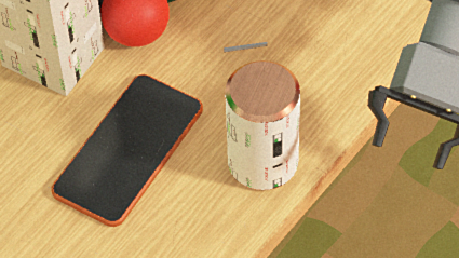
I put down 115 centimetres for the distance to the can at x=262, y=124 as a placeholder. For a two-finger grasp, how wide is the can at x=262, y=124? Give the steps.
Distance from the camera ≈ 147.2 cm
Opposite edges: (227, 125), (298, 125)
Size in the image = 298 − 227 = 71 px
Focal length ≈ 1660 px
Actual size = distance from the camera × size in the image ÷ focal length = 147.2 × 71 ÷ 1660 = 6.3 cm
